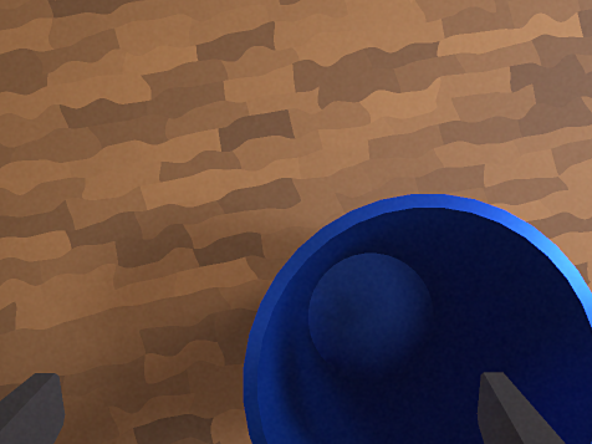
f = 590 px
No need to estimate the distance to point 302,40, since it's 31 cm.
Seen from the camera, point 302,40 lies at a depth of 31 cm.
